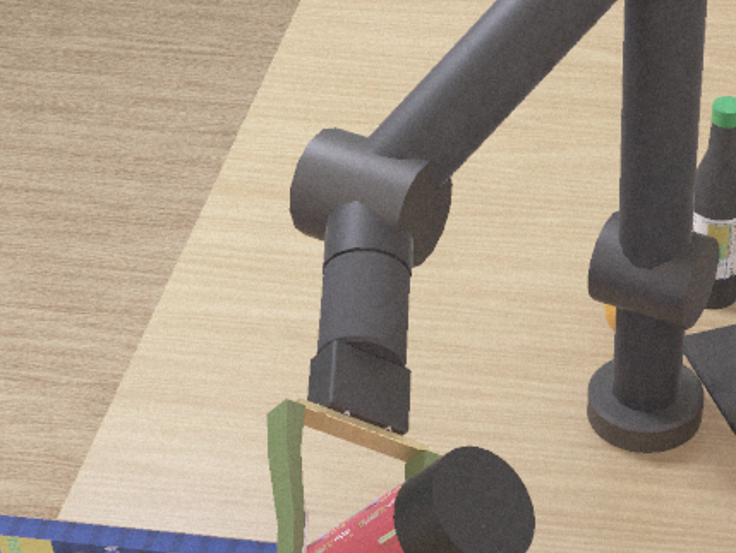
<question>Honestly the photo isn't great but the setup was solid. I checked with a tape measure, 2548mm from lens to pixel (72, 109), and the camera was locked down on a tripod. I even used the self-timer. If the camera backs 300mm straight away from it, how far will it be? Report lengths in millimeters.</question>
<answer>It works out to 2848mm.</answer>
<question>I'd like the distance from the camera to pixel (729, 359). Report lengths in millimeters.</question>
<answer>That's 1215mm.</answer>
